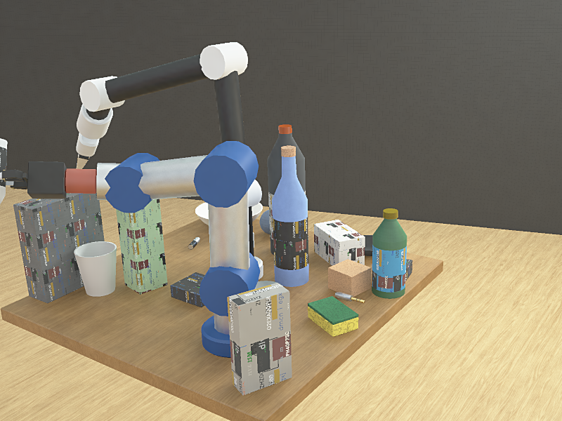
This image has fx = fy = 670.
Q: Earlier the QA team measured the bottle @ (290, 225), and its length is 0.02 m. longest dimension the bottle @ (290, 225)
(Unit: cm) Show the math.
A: 0.02 m can't be right, so I'll go by the picture.
Distance ~ 140.1 cm
Opposite edges: (288, 146), (292, 286)
Apparent size = sqrt((292 - 288)**2 + (286 - 146)**2) = 140 px
Physical size = distance * apparent size / focal length = 140.1 * 140 / 670 = 29.3 cm
